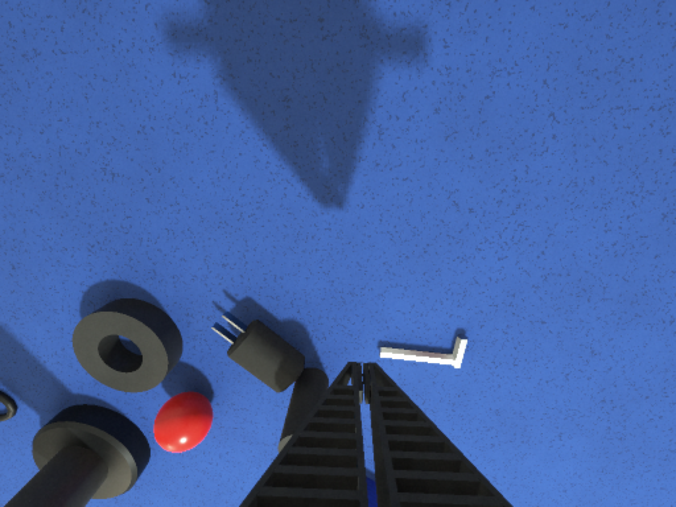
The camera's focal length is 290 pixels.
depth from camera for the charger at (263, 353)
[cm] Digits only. 19.4
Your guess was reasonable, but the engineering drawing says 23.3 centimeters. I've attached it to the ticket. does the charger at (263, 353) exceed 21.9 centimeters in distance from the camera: yes
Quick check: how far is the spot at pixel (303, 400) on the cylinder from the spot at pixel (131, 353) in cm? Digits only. 17.3
